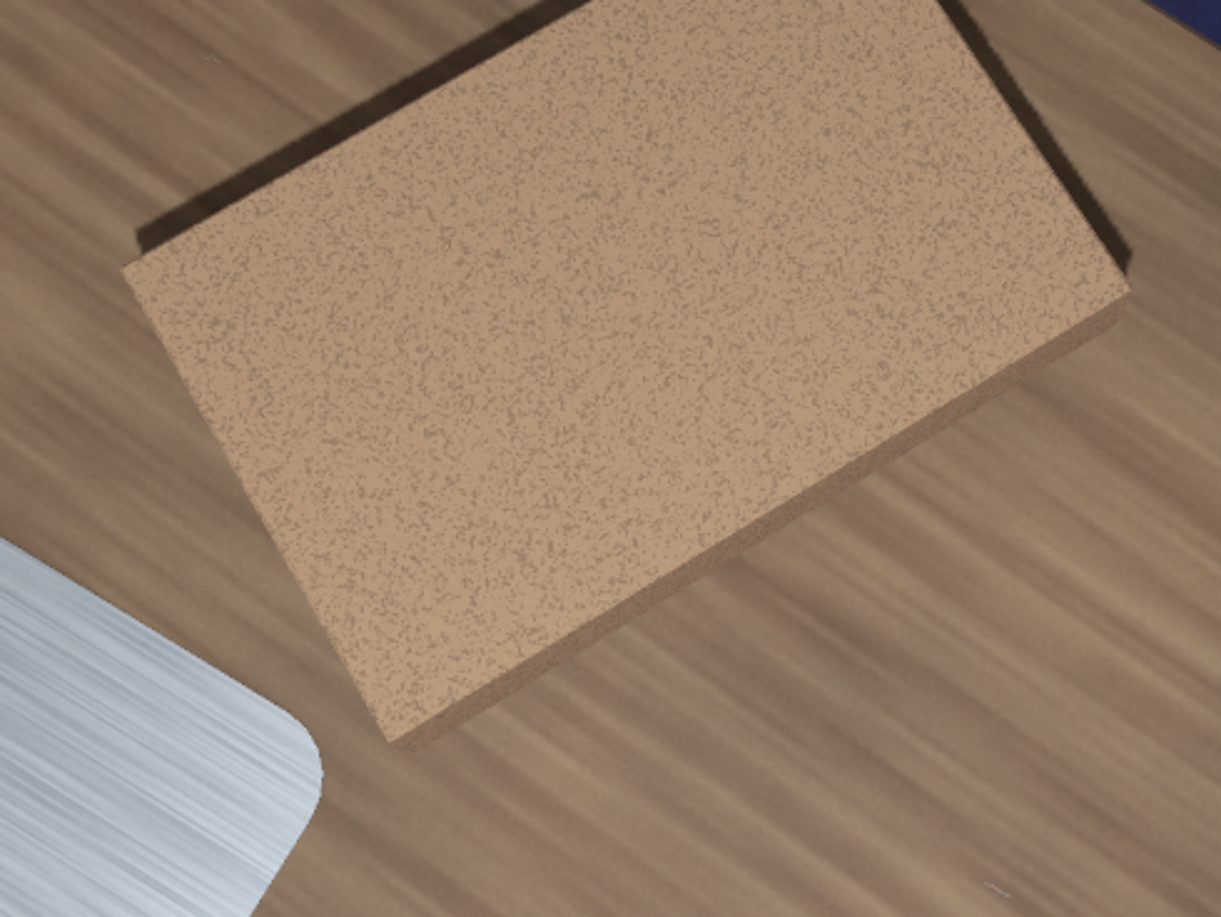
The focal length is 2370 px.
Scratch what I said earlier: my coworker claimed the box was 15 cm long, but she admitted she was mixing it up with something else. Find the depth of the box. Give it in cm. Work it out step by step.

True size ≈ 17.3 cm
Opposite edges: (260, 513), (998, 92)
Size in the image = sqrt((998 - 260)^2 + (513 - 92)^2) = 850 px
Distance from the camera = focal length * true size / size in the image = 2370 * 17.3 / 850 = 48.2 cm
